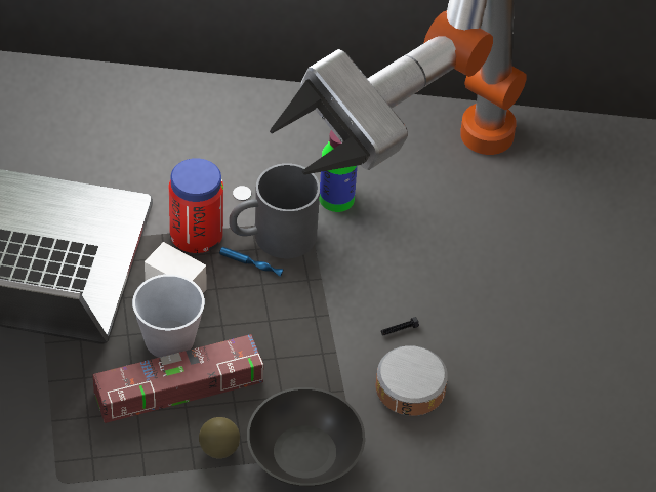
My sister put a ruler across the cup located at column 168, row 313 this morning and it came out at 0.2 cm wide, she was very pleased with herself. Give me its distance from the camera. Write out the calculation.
0.2 cm can't be right, so I'll go by the picture.
Actual size ≈ 8.5 cm
Edge pixels: (138, 324), (204, 302)
Apparent size = √((204 − 138)² + (324 − 302)²) = 70 px
Focal length ≈ 1980 px
Distance from the camera = focal length × actual size ÷ apparent size = 1980 × 8.5 ÷ 70 = 240.4 cm
